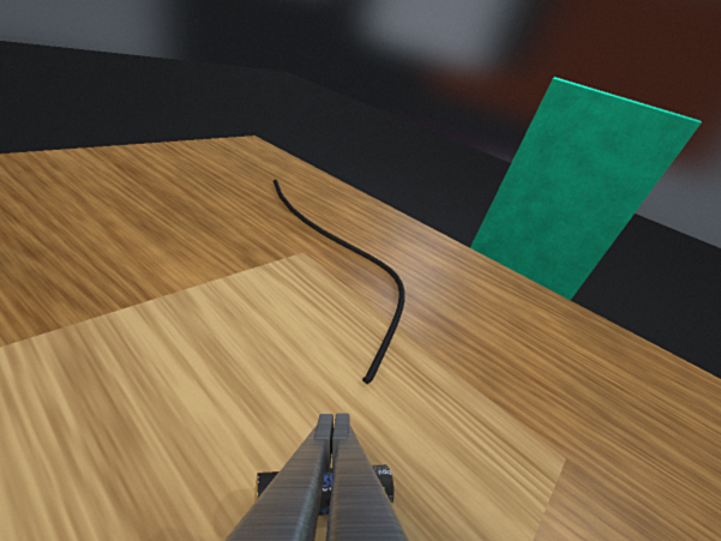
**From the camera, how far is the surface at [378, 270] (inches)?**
about 15.6 inches

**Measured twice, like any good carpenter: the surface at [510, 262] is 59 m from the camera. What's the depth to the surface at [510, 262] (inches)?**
Roughly 59 inches. The 59 m figure must have the wrong number or unit.

